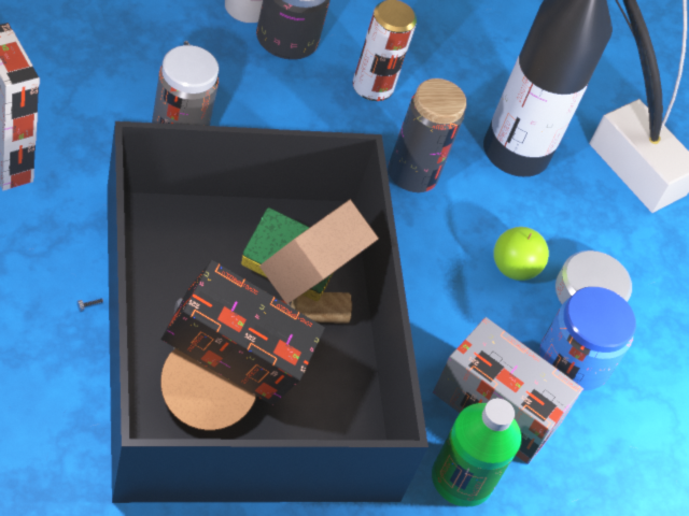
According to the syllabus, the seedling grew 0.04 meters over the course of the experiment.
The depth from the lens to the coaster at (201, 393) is 1.58 meters.
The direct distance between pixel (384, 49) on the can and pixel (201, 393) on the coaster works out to 0.51 meters.
